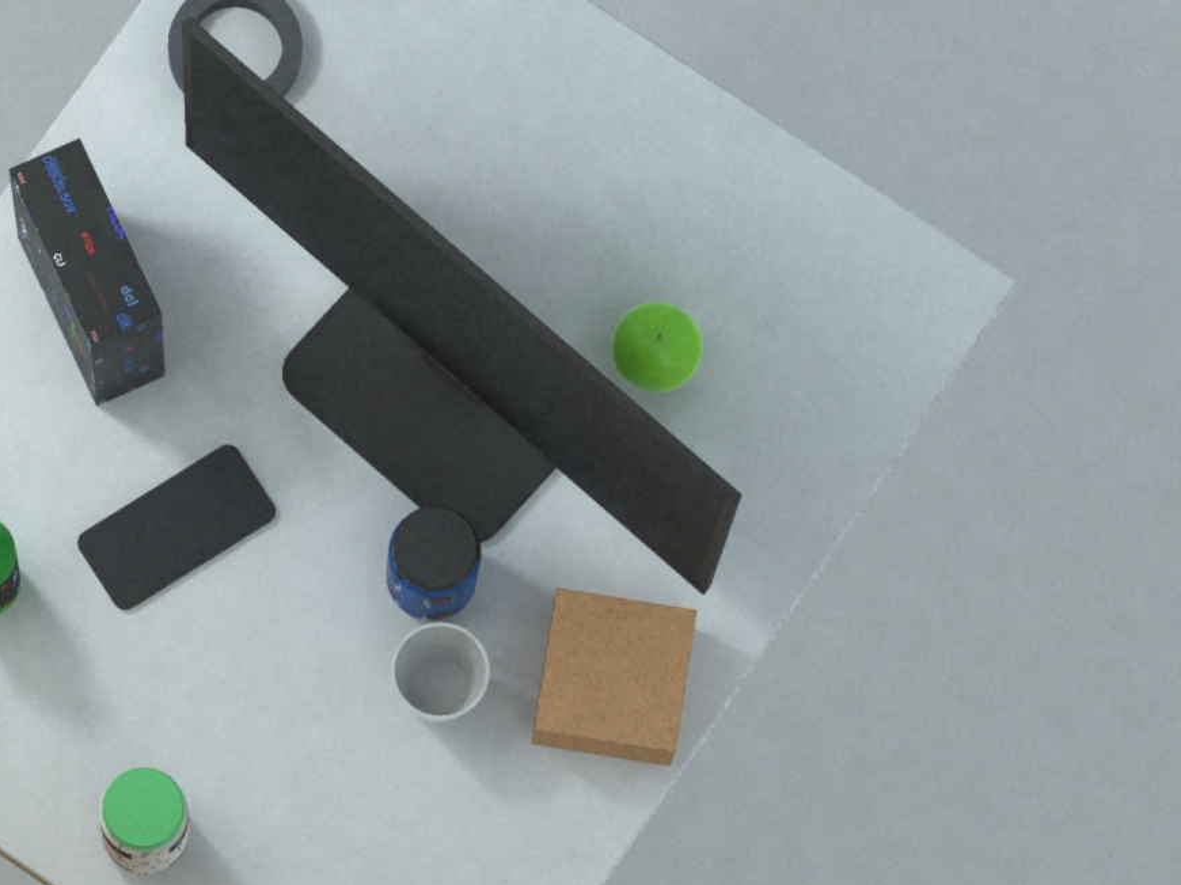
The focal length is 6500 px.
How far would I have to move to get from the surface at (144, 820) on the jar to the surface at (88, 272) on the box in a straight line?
42 centimeters
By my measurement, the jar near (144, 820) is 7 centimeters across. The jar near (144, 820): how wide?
7 centimeters
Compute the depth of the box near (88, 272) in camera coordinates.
514 centimeters
